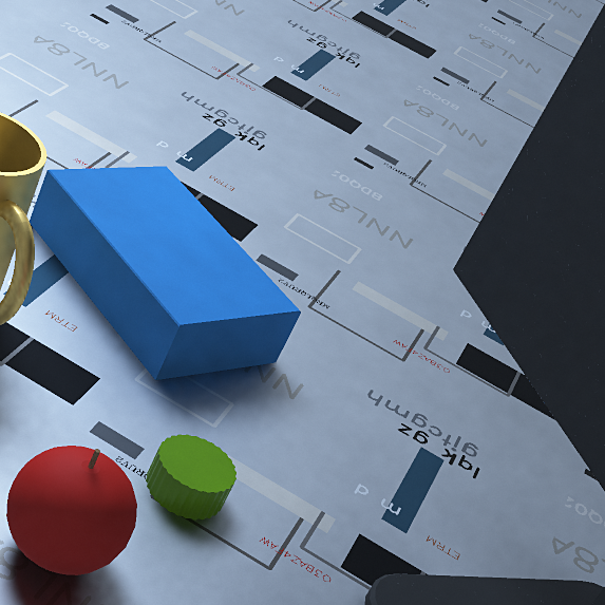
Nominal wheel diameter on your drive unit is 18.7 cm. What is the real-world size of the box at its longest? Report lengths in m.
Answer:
0.165
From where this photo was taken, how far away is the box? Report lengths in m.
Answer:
0.82
